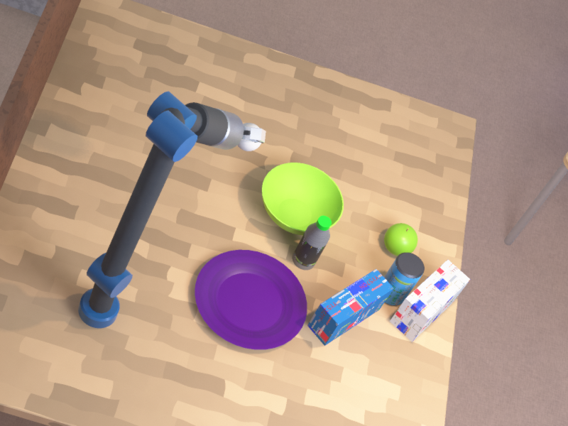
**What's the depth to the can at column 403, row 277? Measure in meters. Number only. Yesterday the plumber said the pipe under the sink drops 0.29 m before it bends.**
2.6

